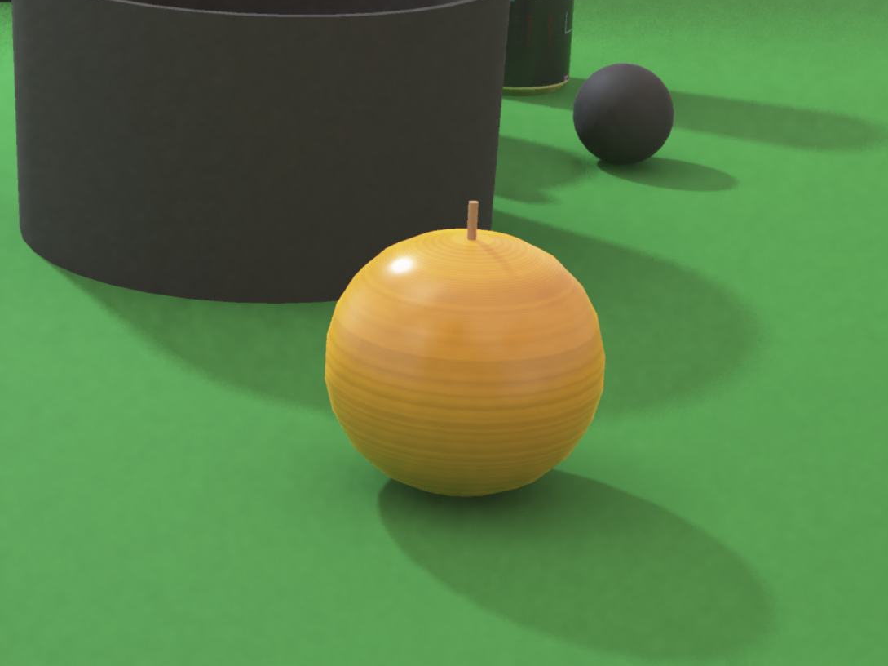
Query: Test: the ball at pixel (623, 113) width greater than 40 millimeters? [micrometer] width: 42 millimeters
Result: yes
